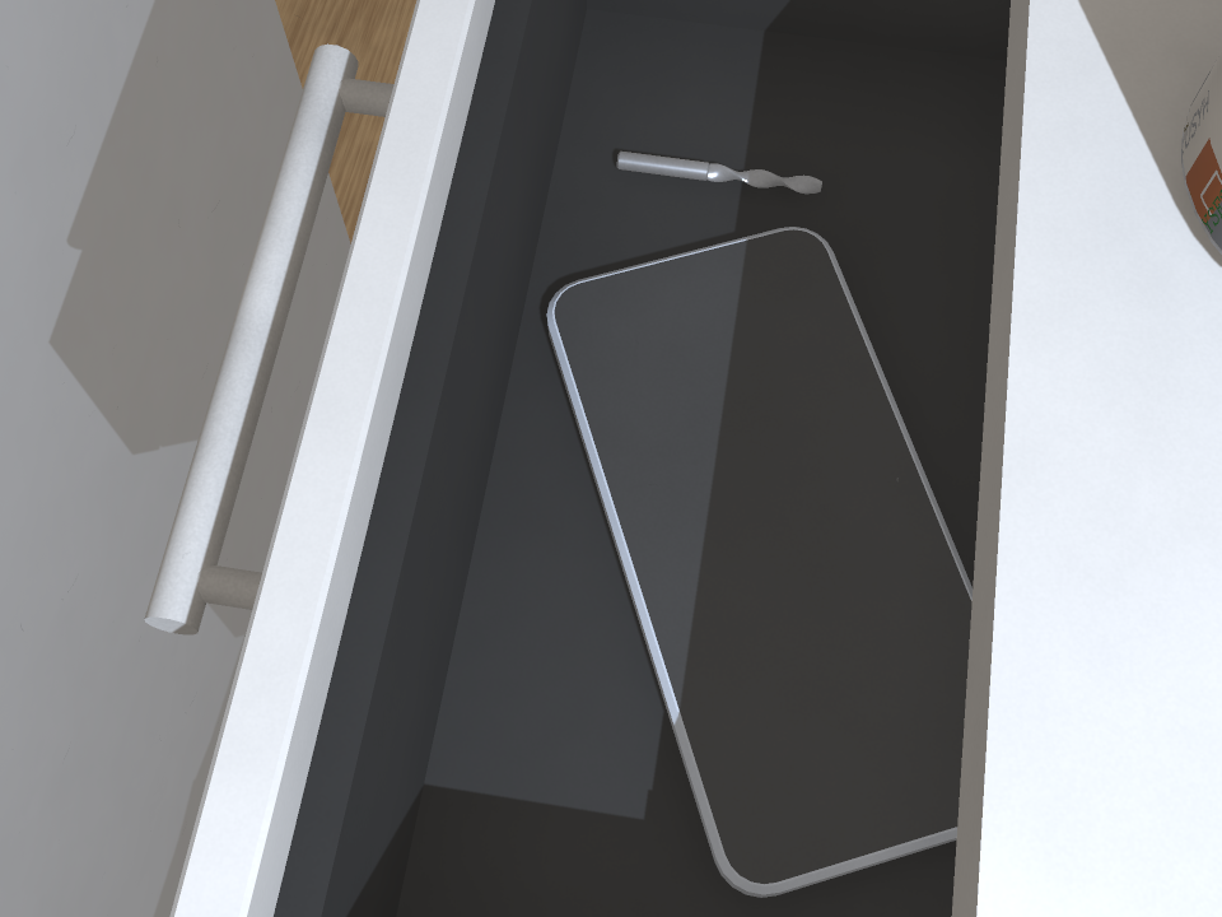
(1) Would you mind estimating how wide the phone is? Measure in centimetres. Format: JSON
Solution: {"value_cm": 7.7}
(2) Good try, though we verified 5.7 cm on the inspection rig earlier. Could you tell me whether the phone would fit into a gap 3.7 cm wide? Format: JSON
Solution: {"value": false}
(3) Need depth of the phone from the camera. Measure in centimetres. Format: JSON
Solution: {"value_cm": 25.8}
